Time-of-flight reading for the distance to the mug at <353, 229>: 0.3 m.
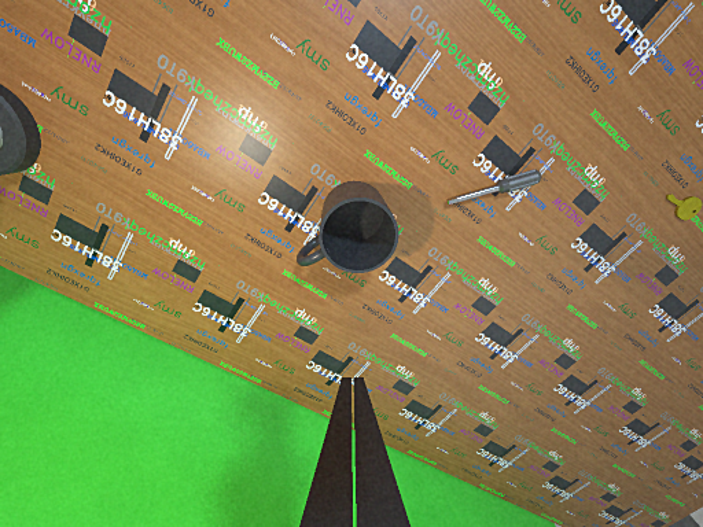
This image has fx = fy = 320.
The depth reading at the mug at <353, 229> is 0.3 m.
